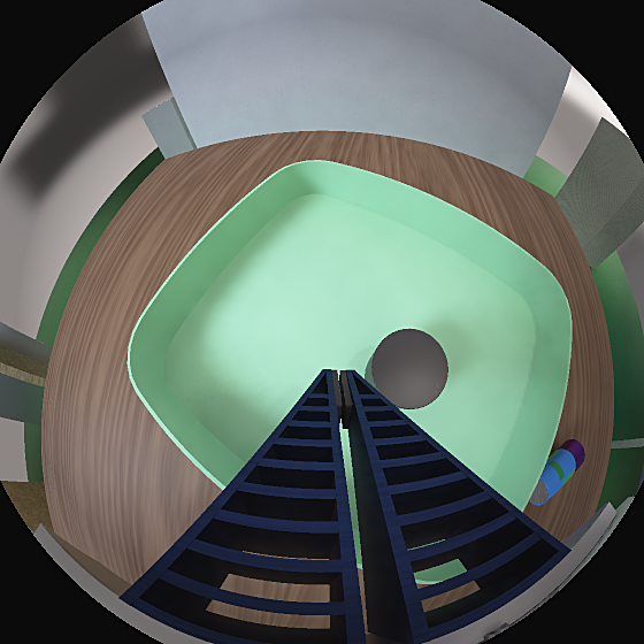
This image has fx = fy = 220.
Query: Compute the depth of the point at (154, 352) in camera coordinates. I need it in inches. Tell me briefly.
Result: Approximately 5.7 inches.
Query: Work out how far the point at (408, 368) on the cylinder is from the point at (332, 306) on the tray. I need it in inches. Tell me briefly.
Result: Around 2.9 inches.
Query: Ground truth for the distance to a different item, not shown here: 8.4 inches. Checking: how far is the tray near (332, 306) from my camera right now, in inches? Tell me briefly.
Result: Somewhere near 6.4 inches.
